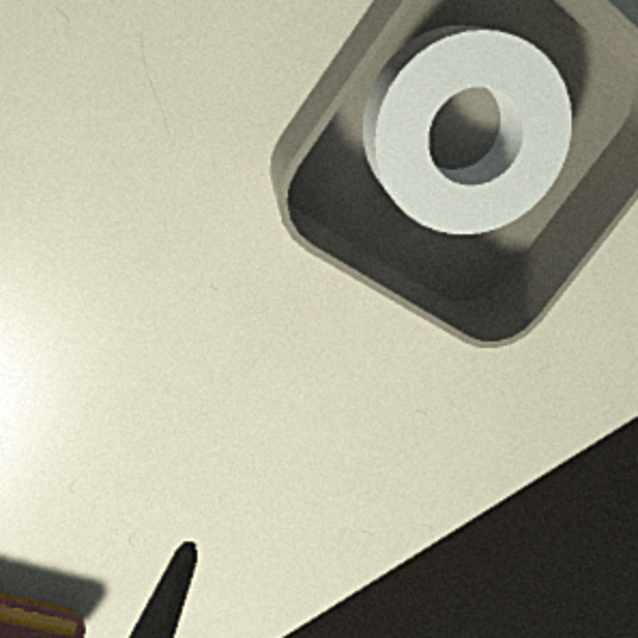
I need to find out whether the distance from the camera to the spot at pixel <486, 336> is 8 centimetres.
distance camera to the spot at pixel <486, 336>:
23 centimetres
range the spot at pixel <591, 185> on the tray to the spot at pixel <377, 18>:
10 centimetres
